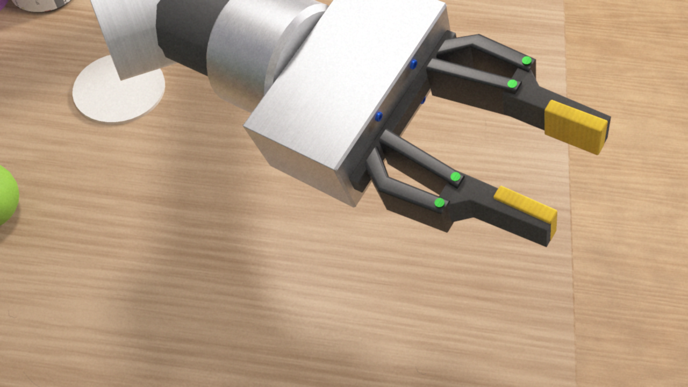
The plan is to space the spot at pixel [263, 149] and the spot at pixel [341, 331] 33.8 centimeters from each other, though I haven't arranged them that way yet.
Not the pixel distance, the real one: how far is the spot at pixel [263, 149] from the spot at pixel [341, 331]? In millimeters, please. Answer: 254 millimetres
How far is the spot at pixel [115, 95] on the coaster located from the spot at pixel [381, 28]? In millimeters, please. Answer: 425 millimetres
